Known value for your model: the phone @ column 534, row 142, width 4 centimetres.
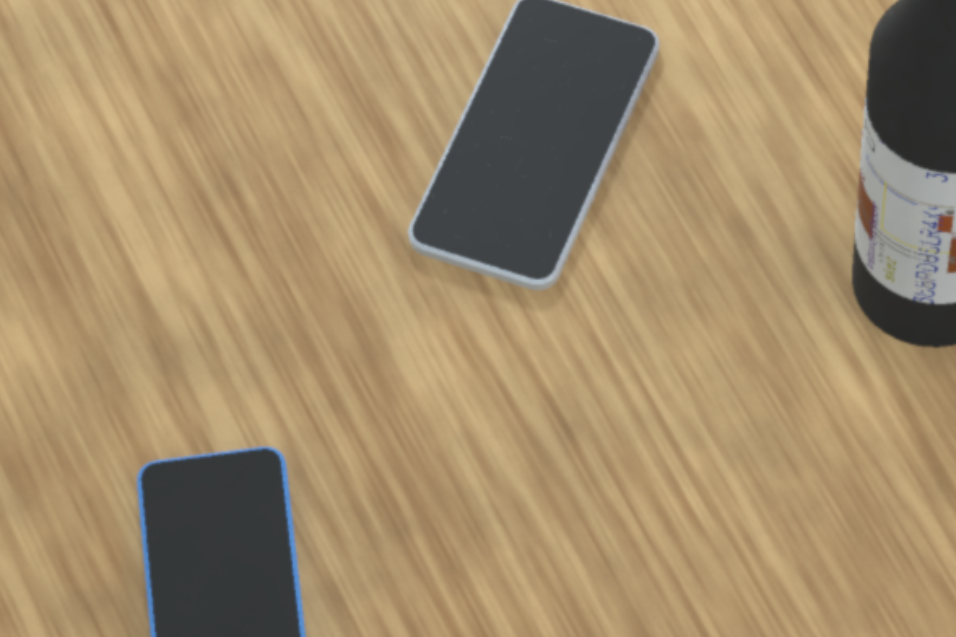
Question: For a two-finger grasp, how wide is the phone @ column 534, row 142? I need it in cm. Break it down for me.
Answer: Physical size ≈ 4.0 cm, as given
So the width is 4.0 cm.
